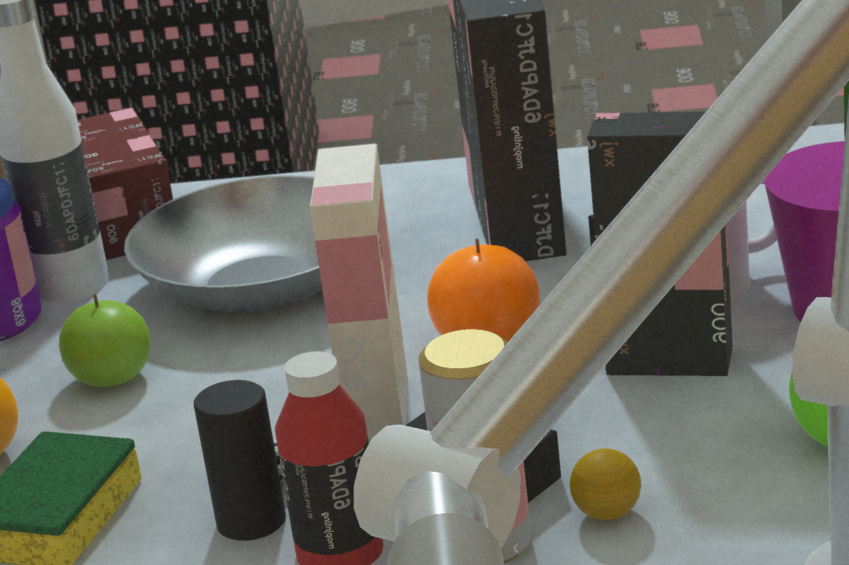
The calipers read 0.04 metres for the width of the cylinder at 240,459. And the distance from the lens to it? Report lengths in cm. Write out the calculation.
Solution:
True size = 4.0 cm (from the question)
Edges: (205, 466), (275, 454)
Size in the image = sqrt((275 - 205)**2 + (466 - 454)**2) = 71 px
Focal length ~ 2120 px
Depth = focal length * true size / size in the image = 2120 * 4.0 / 71 = 119.4 cm
